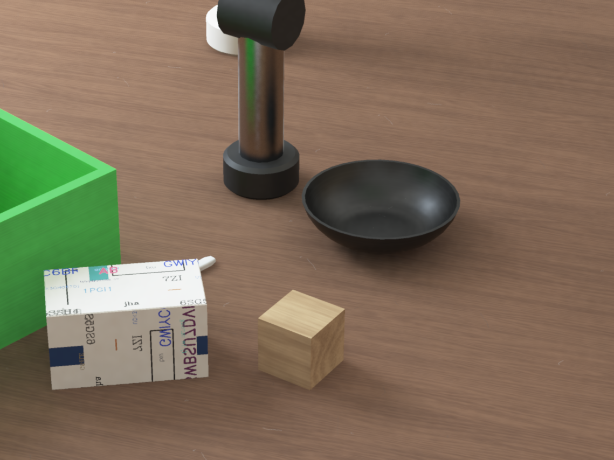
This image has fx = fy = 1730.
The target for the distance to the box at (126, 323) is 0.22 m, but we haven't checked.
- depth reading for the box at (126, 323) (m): 1.39
